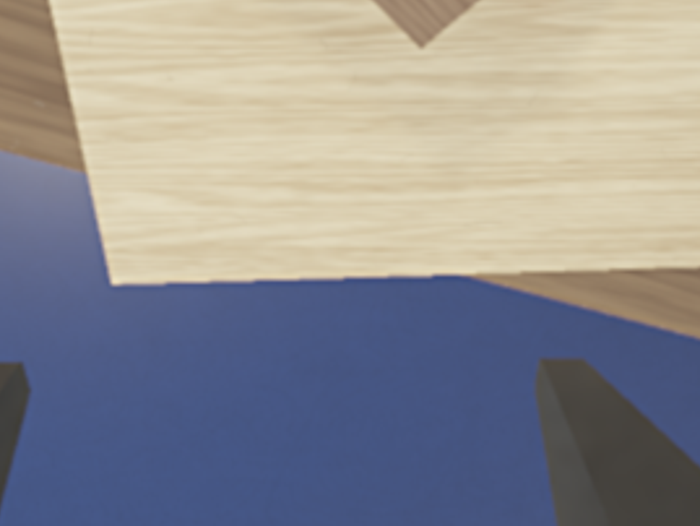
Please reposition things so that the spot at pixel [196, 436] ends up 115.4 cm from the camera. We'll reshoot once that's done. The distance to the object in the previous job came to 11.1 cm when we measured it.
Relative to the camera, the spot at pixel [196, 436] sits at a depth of 179.4 cm.
